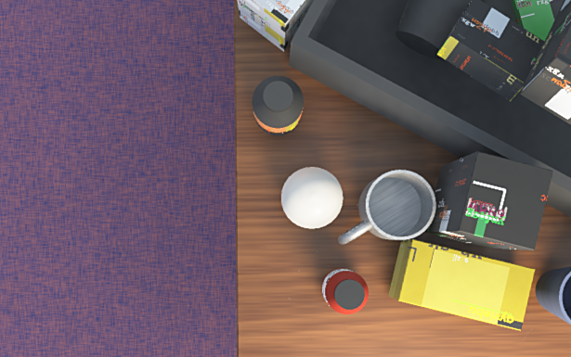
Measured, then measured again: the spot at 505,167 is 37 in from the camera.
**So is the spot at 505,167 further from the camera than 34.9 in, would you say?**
Yep.

